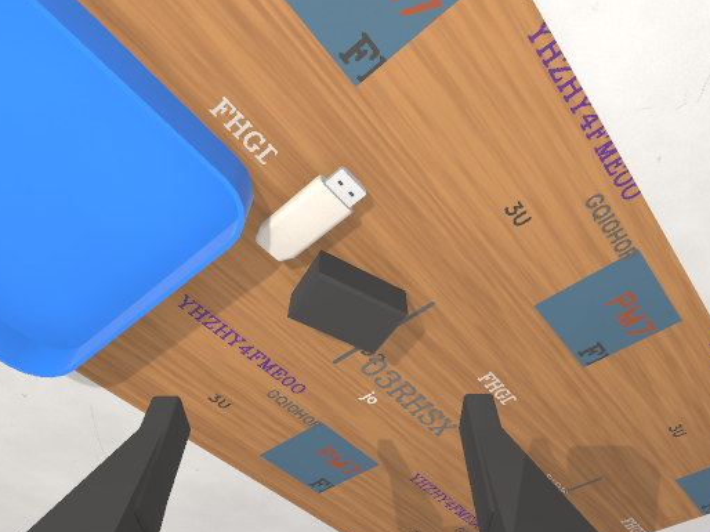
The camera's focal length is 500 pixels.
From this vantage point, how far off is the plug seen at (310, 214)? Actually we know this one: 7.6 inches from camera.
7.6 inches

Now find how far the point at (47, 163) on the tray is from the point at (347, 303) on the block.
approximately 4.9 inches

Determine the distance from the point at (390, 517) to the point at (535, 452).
approximately 4.3 inches

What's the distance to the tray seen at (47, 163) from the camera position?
approximately 7.3 inches

